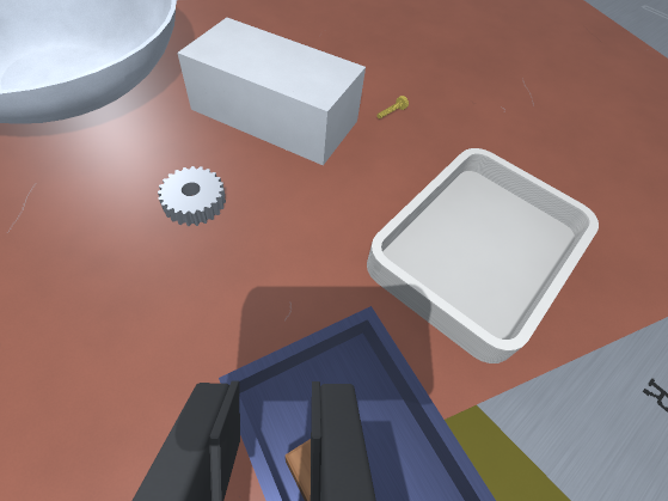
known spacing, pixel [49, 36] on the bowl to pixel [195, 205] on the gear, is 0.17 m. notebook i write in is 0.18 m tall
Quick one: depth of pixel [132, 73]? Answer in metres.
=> 0.19
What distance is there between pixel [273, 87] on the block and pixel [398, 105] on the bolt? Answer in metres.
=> 0.079
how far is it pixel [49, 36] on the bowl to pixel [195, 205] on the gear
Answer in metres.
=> 0.17
